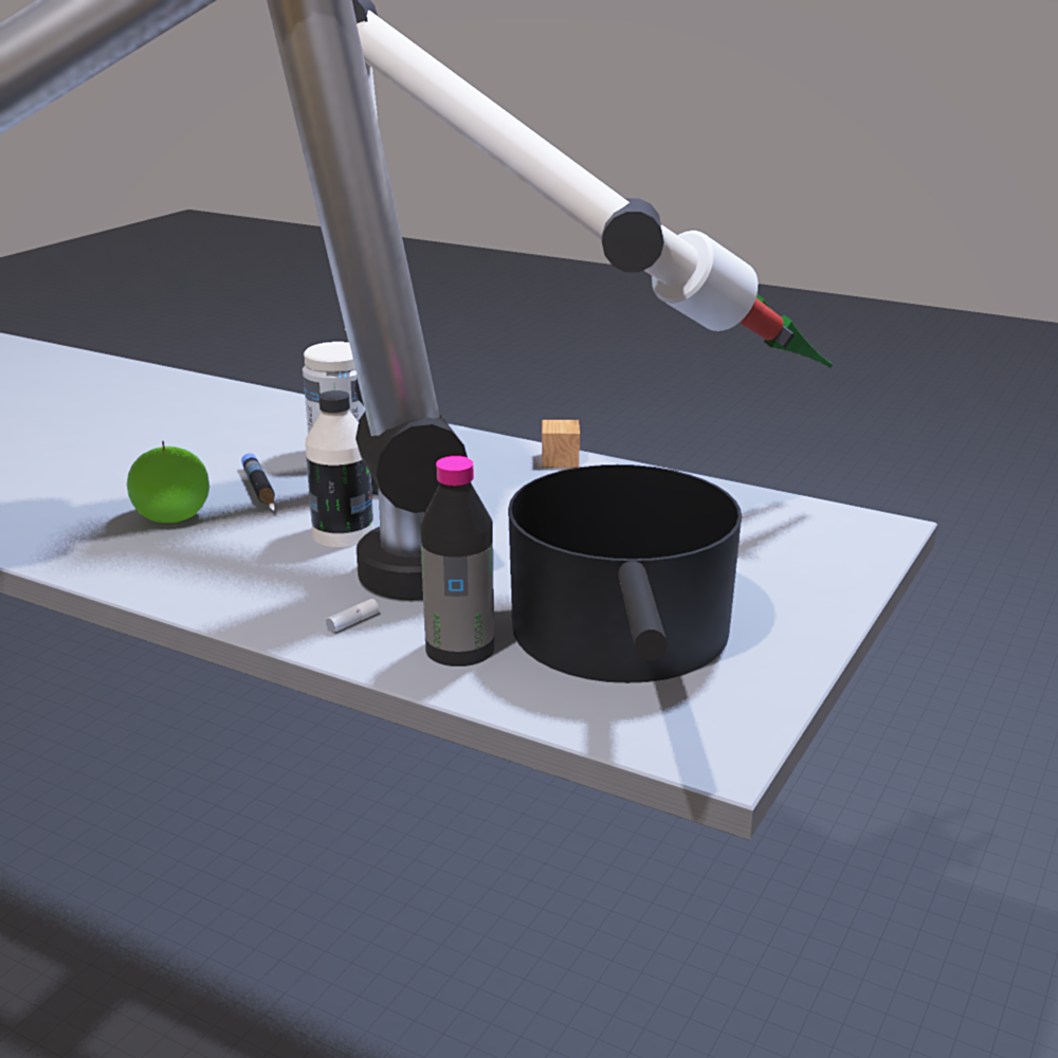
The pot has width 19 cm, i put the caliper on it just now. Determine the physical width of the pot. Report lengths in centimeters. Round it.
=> 19
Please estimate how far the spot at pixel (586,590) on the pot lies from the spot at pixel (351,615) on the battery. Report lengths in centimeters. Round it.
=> 24
